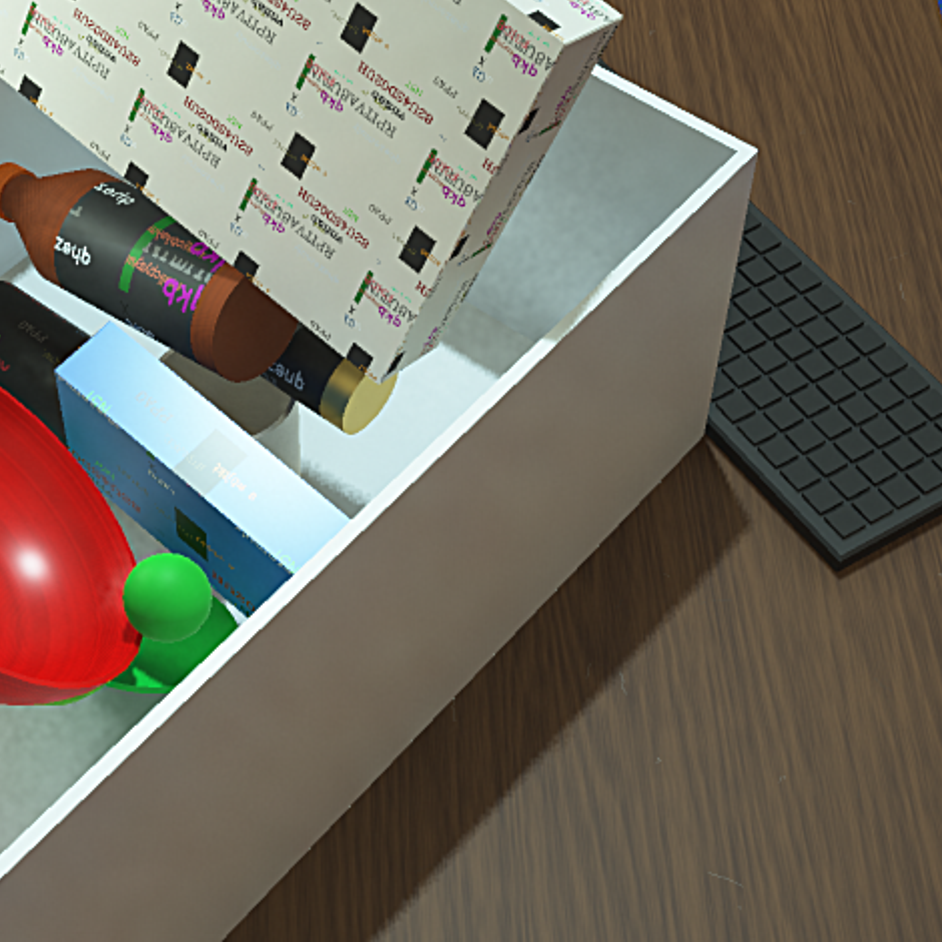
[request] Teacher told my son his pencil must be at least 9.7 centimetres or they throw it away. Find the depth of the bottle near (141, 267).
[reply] Approx. 110.2 centimetres
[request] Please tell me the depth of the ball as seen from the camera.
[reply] Approx. 96.9 centimetres
